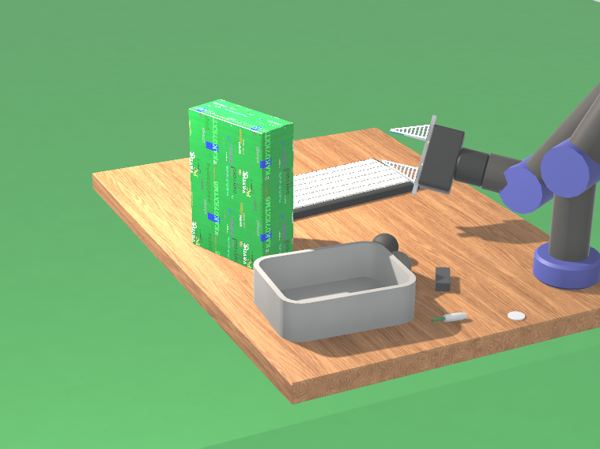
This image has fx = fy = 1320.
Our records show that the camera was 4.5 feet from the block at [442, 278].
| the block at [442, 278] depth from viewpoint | 4.5 feet |
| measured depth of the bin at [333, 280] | 4.5 feet |
